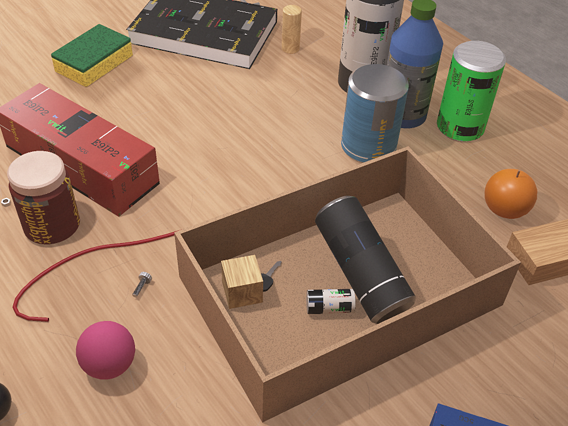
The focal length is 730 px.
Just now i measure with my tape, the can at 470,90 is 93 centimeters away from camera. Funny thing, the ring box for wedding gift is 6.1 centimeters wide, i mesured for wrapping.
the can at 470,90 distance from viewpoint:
93 centimeters
